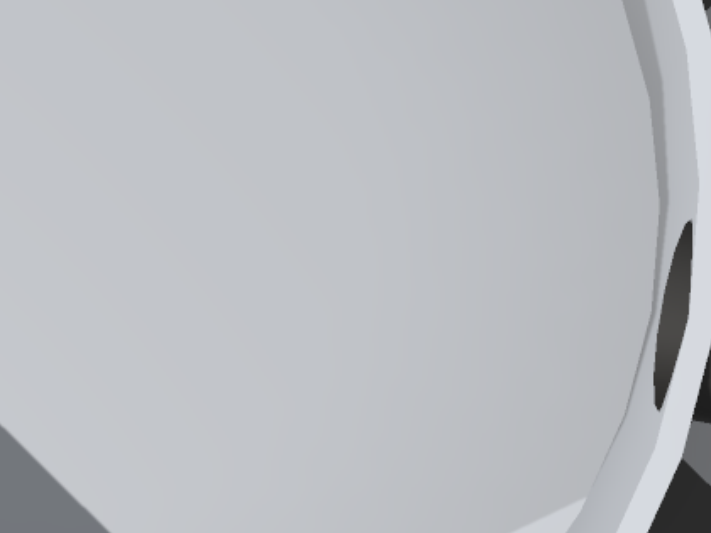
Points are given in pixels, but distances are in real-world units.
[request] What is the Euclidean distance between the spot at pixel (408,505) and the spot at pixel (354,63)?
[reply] 5.8 centimeters or so.
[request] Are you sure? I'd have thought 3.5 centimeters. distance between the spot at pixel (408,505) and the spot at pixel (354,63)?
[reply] Just about 5.8 centimeters.
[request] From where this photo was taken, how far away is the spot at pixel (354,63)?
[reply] Approximately 49.9 centimeters.
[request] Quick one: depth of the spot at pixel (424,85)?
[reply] Somewhere near 49.9 centimeters.
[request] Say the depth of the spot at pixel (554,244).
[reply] Around 49.7 centimeters.
